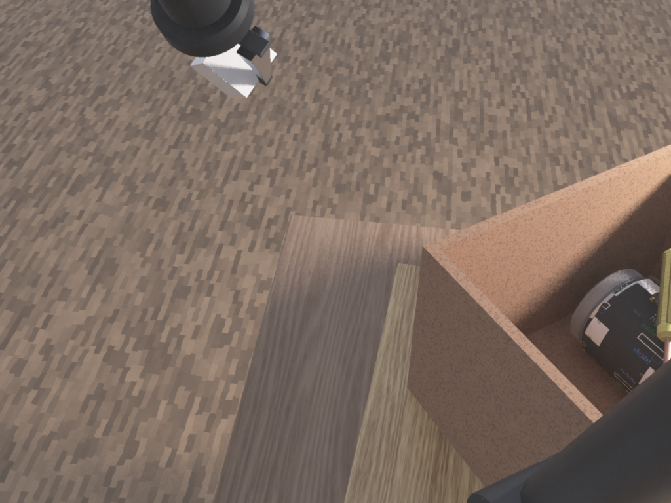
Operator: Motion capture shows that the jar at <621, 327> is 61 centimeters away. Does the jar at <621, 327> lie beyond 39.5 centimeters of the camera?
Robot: yes
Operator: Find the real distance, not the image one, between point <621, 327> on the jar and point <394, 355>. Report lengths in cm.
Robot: It comes to 19.7 centimeters.
